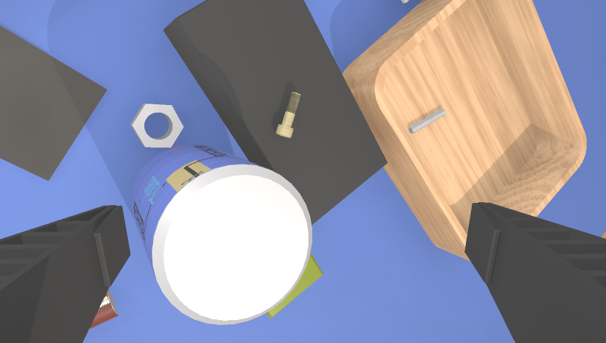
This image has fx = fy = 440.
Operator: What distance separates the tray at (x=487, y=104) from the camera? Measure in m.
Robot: about 0.391 m
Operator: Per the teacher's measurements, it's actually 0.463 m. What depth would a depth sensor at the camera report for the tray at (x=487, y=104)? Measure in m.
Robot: 0.463 m
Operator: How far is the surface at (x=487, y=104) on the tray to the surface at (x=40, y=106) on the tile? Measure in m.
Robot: about 0.405 m
